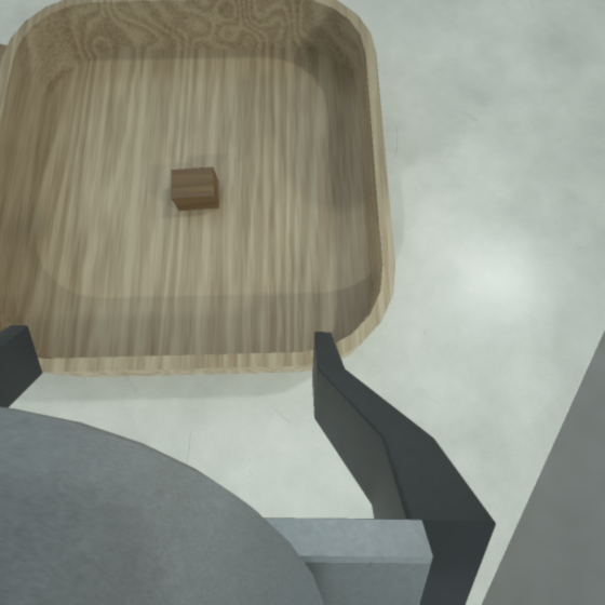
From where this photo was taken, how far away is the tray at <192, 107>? 10.9 inches.
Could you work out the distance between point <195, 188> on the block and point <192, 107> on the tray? 3.1 inches.
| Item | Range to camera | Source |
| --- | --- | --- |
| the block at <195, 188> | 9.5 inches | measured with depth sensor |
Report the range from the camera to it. 9.5 inches.
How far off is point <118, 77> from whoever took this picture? 11.2 inches.
